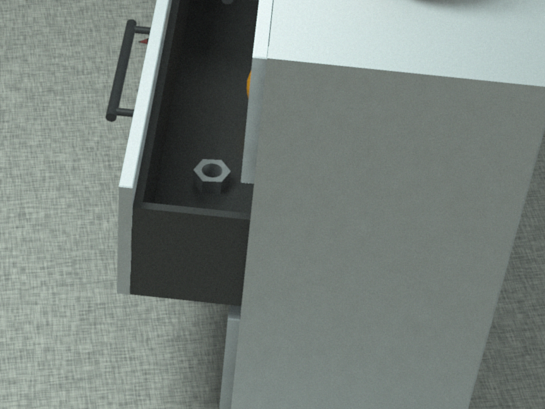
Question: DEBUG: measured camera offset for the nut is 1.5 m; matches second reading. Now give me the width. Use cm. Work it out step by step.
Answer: Depth ~ 150.0 cm, as given
Endpoints: (193, 175), (229, 177)
Size in pixels = sqrt((229 - 193)**2 + (177 - 175)**2) = 36 px
Focal length ~ 1490 px
Real size = depth * size in pixels / focal length = 150.0 * 36 / 1490 = 3.6 cm
